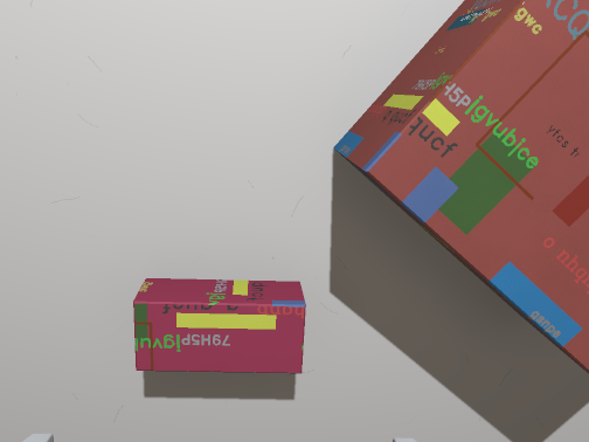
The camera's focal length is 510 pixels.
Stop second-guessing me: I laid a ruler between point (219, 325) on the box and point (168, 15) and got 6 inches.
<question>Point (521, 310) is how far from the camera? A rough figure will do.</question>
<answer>The depth is 8 inches.</answer>
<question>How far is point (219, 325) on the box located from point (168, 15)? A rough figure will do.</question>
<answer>It's 6 inches, as stated.</answer>
